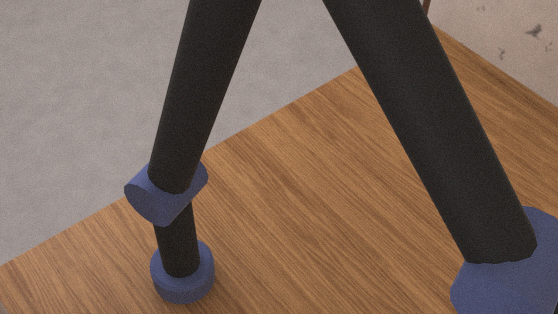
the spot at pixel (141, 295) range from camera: 70 centimetres
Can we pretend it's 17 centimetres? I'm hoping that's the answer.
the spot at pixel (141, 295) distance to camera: 70 centimetres
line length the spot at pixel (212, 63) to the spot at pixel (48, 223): 125.1 centimetres
